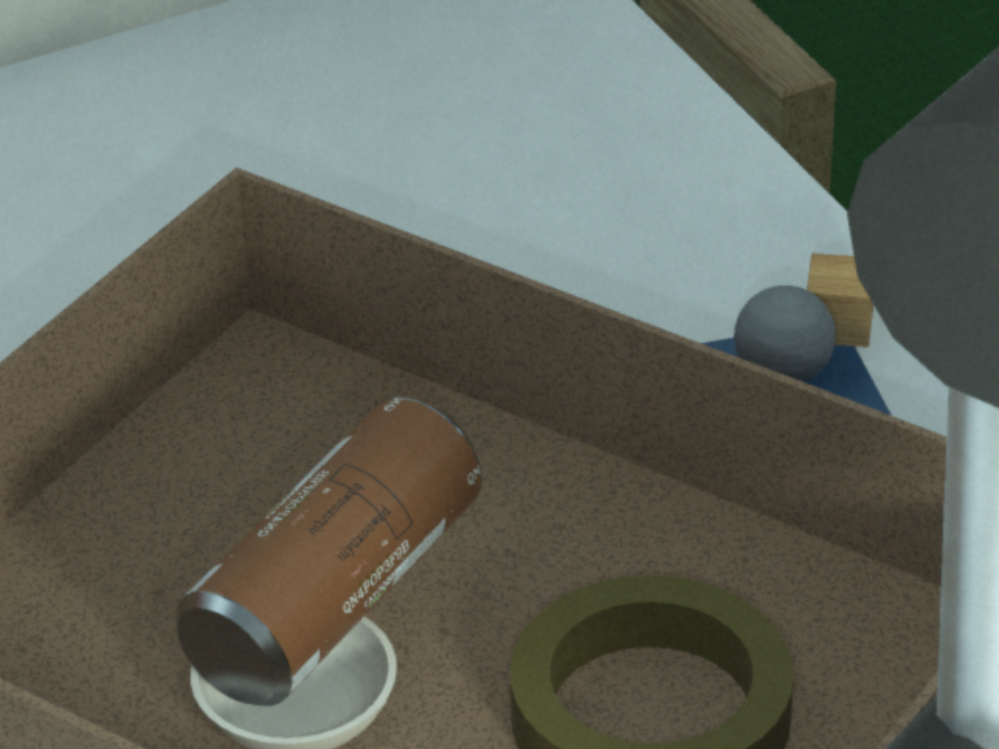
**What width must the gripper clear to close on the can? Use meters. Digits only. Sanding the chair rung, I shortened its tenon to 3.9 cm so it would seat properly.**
0.052

